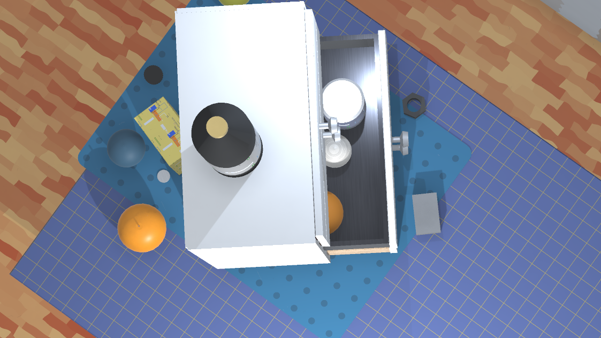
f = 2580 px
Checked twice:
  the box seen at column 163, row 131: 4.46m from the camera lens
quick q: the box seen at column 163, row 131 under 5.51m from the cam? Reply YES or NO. YES
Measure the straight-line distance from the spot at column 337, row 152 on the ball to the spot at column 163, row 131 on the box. It comes to 0.31m.
